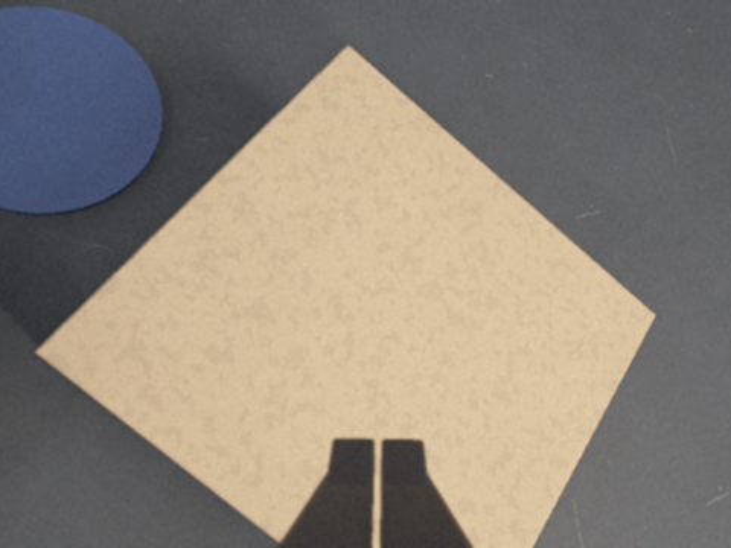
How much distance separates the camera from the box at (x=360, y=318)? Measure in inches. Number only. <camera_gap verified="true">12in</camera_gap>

12

